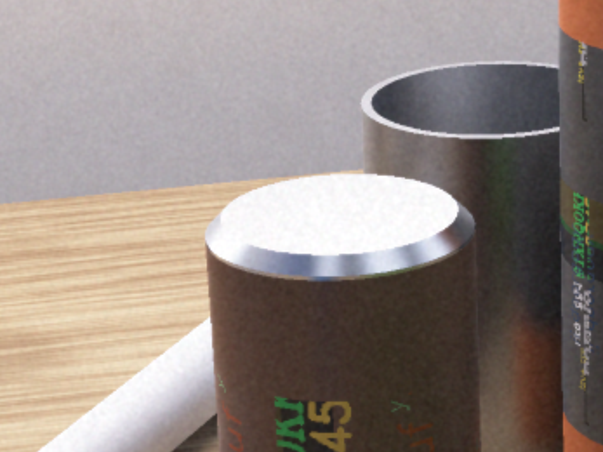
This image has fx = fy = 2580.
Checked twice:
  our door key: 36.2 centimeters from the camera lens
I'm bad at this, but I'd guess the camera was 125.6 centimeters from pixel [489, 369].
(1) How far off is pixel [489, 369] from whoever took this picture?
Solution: About 74.9 centimeters.
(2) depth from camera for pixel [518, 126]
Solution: About 79.9 centimeters.
